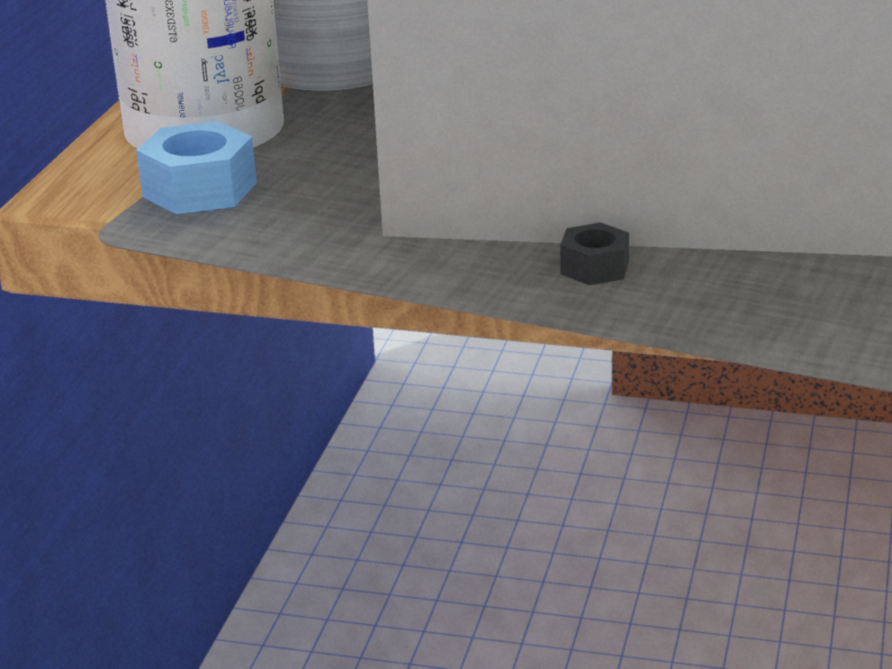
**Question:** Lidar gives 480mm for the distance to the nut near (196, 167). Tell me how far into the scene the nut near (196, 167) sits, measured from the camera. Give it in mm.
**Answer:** 480mm

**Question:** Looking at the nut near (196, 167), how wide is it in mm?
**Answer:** 31mm

